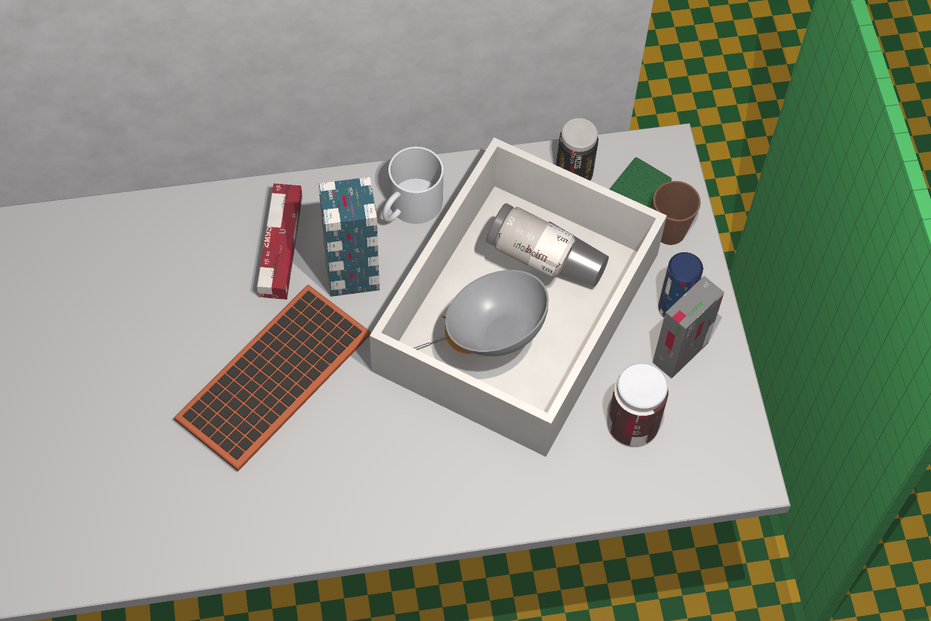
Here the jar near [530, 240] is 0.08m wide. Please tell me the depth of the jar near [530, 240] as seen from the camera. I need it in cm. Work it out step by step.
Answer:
True size = 8.0 cm (as stated)
Endpoints: (519, 261), (540, 219)
Size in the image = sqrt((540 - 519)**2 + (261 - 219)**2) = 47 px
Focal length ~ 1780 px
Depth = focal length * true size / size in the image = 1780 * 8.0 / 47 = 303.0 cm
